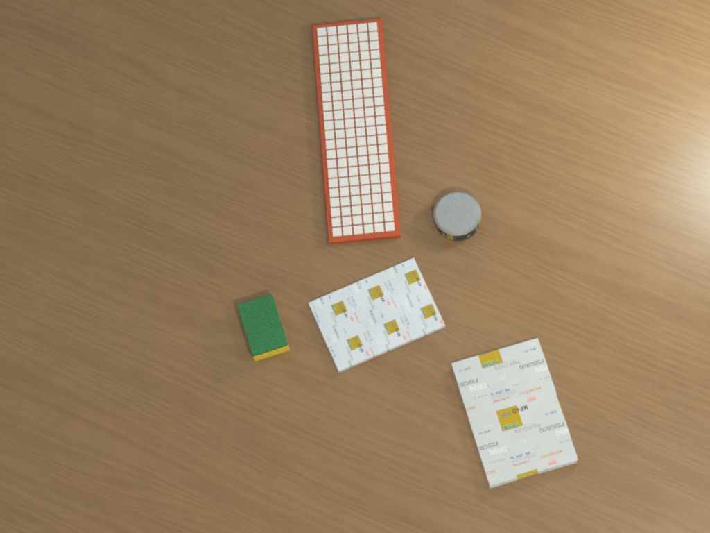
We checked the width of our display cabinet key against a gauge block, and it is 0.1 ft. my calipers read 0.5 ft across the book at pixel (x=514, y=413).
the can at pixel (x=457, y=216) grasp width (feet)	0.3
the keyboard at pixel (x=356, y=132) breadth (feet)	0.4
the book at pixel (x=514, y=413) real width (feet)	0.5
